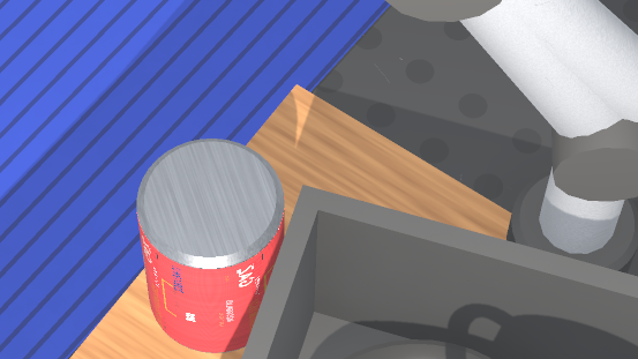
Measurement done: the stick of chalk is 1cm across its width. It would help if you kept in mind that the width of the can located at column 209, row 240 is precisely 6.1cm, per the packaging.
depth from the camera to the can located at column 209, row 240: 81.7cm.
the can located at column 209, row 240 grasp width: 6.1cm.
